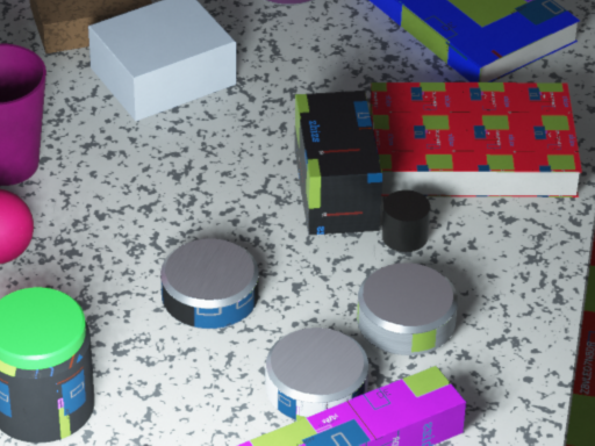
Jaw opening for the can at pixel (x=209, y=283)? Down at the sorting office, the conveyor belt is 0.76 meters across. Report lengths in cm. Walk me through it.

Depth ≈ 190.2 cm
Edge pixels: (160, 283), (258, 283)
Span in pixels = 258 − 160 = 98 px
Focal length ≈ 2210 px
Actual span = depth × span in pixels / focal length = 190.2 × 98 / 2210 = 8.4 cm
